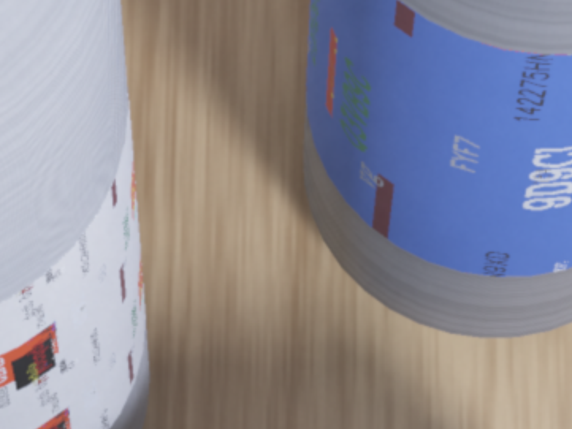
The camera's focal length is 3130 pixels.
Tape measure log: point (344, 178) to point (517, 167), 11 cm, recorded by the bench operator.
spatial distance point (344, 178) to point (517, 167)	11 cm
